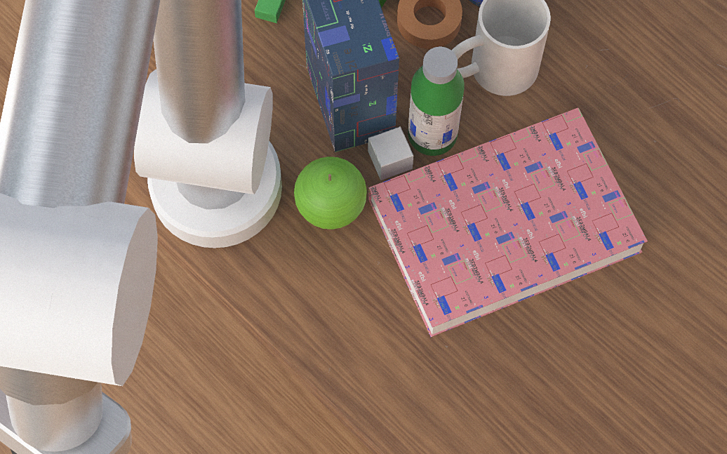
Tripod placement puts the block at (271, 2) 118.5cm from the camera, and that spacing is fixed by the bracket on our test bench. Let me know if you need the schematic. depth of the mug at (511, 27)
117.1cm from the camera.

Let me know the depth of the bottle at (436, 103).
107.4cm from the camera.

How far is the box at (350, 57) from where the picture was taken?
The depth is 104.2cm.

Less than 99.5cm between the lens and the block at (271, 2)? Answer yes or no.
no

